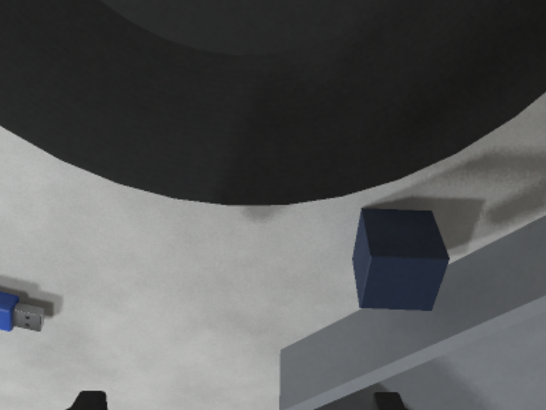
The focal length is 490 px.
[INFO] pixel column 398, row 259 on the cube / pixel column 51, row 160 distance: 0.124 metres.
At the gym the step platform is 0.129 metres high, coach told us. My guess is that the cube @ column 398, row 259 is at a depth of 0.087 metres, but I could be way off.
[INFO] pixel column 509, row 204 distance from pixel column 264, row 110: 0.098 metres.
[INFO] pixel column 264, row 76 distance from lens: 0.143 metres.
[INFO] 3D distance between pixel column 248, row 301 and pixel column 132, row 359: 0.074 metres.
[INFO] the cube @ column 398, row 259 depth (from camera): 0.159 metres.
